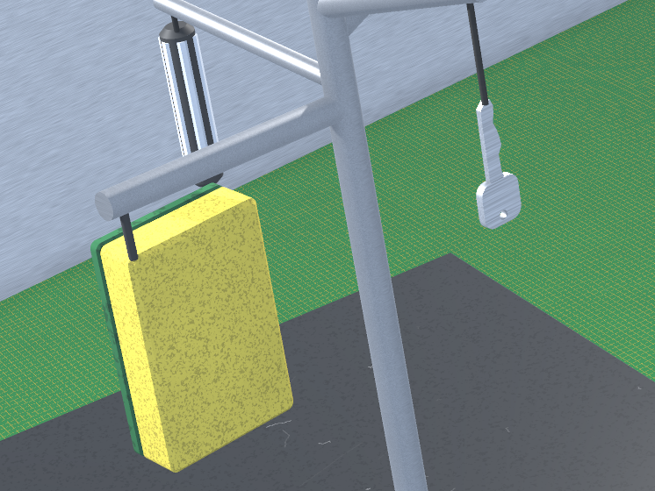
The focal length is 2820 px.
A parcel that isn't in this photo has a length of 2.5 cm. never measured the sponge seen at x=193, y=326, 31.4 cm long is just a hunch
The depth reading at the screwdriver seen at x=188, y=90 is 124.4 cm.
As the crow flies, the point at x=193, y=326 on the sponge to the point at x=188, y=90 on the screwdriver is 15 cm.
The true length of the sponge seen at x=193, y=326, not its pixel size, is 10.3 cm.
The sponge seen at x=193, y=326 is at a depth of 113.1 cm.
